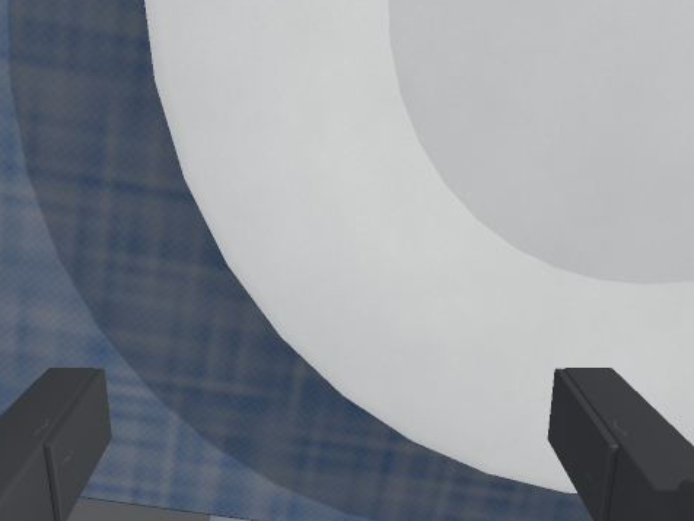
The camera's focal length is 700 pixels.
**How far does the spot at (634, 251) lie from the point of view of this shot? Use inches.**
7.5 inches

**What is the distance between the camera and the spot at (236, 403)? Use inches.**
7.9 inches

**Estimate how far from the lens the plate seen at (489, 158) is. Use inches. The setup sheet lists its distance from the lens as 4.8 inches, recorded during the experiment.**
4.8 inches

